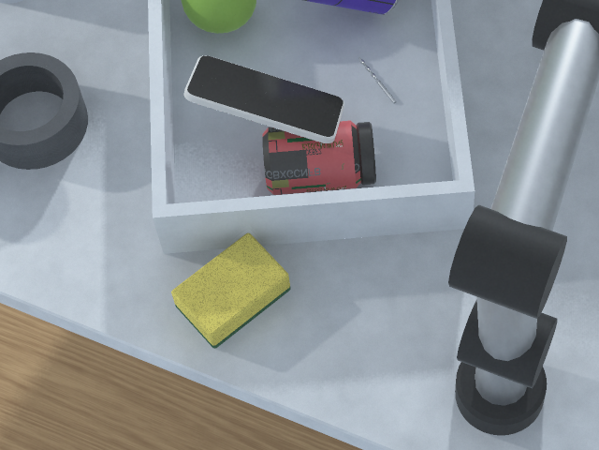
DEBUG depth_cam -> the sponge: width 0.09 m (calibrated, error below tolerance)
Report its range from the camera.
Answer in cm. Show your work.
True size = 9.0 cm (your figure)
Opposite edges: (209, 261), (254, 318)
Size in the image = sqrt((254 - 209)^2 + (318 - 261)^2) = 73 px
Focal length: about 1570 px
Distance = focal length * true size / size in the image = 1570 * 9.0 / 73 = 193.6 cm
